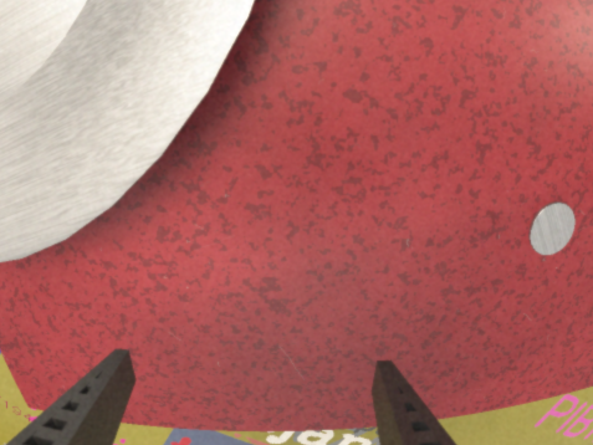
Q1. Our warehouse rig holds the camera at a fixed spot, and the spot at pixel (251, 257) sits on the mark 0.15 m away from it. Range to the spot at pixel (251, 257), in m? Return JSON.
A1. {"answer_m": 0.15}

